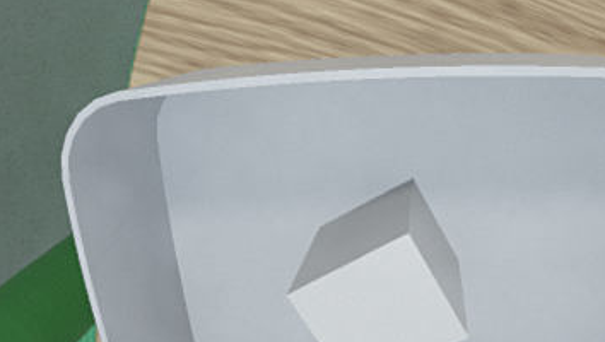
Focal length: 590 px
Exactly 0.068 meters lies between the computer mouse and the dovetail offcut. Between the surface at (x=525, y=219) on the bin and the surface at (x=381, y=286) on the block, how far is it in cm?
9.7 centimeters

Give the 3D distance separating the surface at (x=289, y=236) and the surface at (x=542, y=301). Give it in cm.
13 centimeters

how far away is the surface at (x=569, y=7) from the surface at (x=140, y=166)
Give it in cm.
20.6 centimeters

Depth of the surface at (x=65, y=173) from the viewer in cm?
20.9 centimeters

